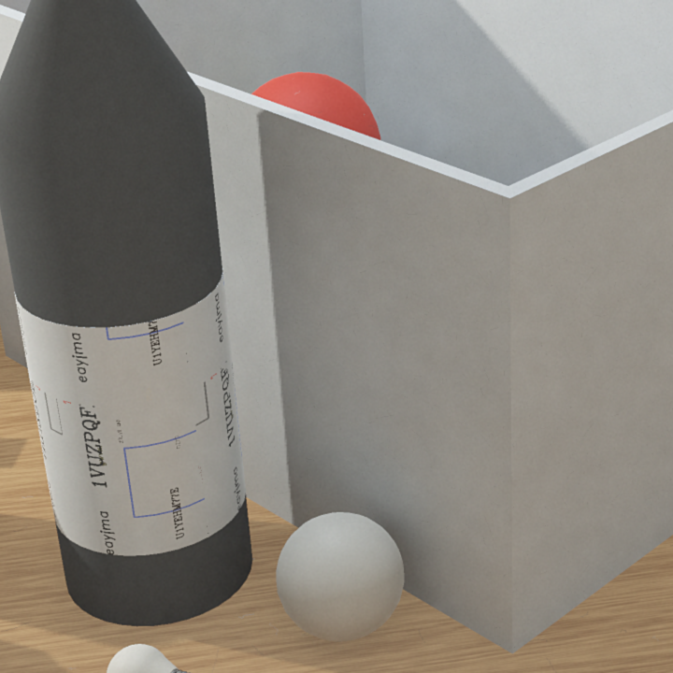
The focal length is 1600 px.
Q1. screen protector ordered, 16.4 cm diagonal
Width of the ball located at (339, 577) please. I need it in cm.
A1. 5.5 cm.

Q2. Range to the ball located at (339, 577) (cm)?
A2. 68.5 cm.

